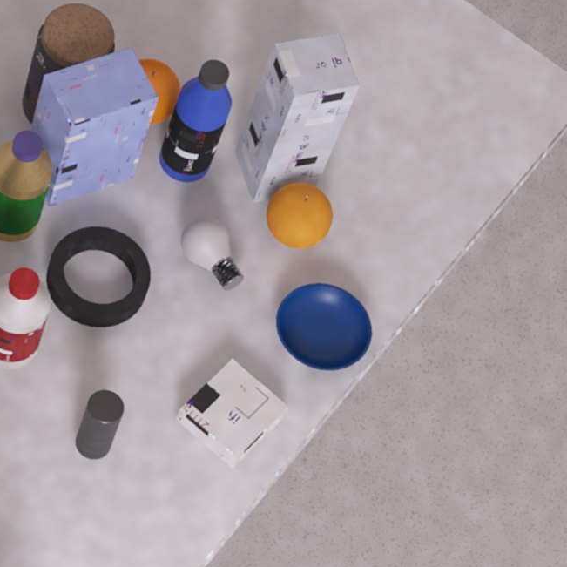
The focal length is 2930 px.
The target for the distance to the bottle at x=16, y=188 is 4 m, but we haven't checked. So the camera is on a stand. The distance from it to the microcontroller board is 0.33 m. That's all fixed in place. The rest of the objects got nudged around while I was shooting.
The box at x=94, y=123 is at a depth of 3 m.
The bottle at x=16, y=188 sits 3 m from the camera.
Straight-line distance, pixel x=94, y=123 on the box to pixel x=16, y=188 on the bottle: 0.1 m.
